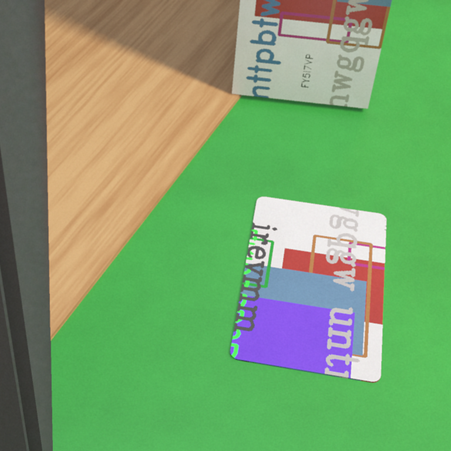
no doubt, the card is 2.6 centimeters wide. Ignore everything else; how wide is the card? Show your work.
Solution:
Real size = 2.6 cm (given)
Answer: 2.6 cm
